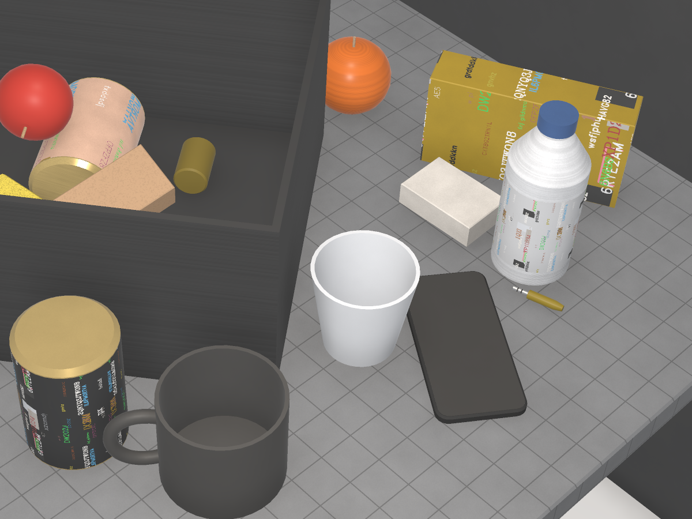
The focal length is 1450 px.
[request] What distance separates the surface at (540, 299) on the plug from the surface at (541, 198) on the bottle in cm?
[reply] 9.2 centimeters
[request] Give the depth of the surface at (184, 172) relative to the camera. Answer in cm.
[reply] 121 centimeters
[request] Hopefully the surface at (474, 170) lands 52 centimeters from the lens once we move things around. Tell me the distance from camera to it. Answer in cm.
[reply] 126.6 centimeters
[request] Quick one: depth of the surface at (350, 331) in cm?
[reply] 106.9 centimeters
